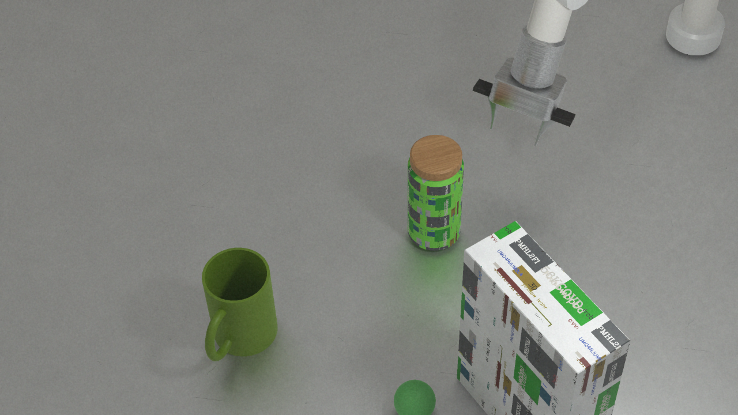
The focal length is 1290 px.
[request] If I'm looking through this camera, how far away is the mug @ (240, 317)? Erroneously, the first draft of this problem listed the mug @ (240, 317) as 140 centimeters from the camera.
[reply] About 131.7 centimeters.
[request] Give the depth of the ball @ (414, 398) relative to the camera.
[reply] Looks like 129.1 centimeters.
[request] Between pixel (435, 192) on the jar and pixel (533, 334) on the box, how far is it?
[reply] The distance is about 28 centimeters.
